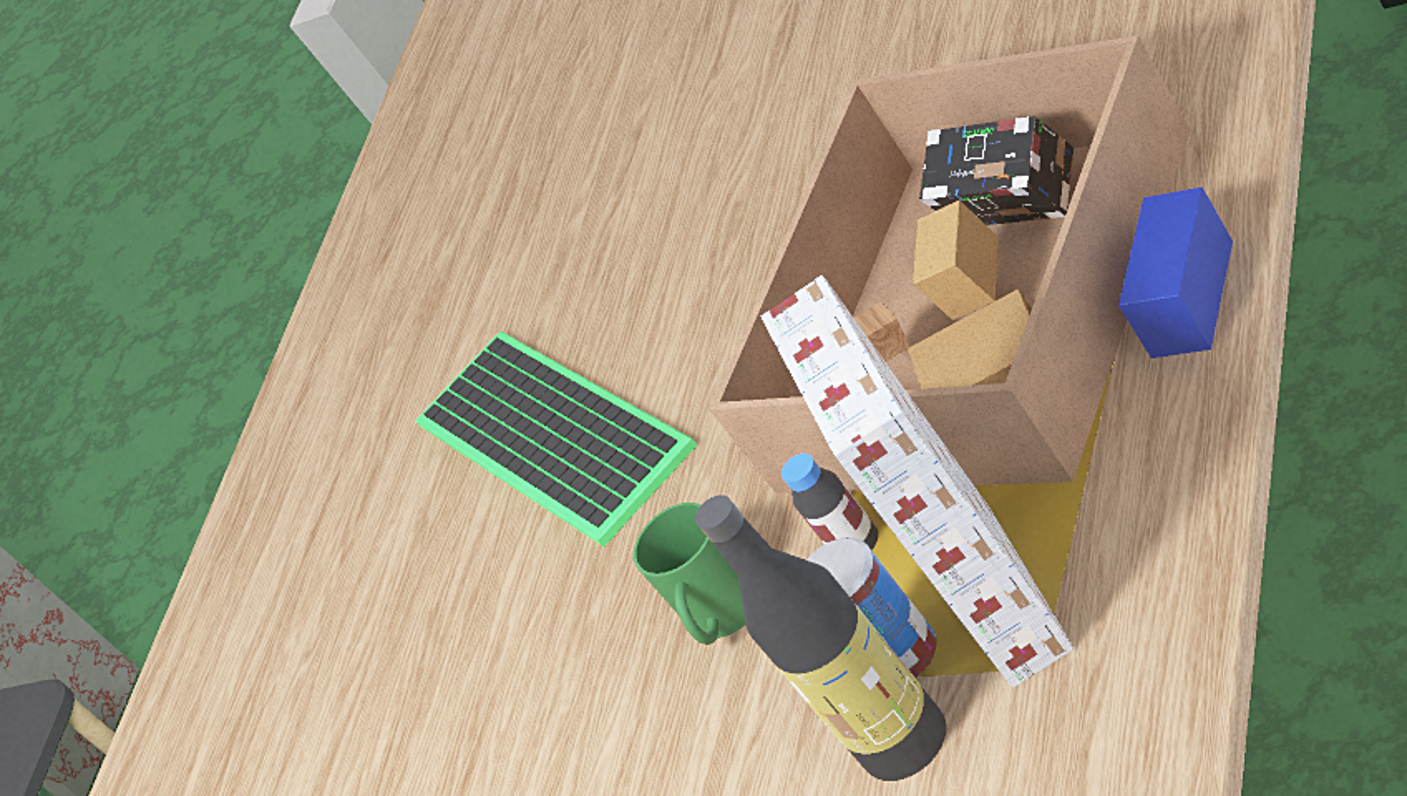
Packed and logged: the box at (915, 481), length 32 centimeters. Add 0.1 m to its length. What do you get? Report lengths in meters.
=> 0.42 m
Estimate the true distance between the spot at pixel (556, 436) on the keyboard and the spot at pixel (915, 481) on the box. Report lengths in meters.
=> approx. 0.64 m
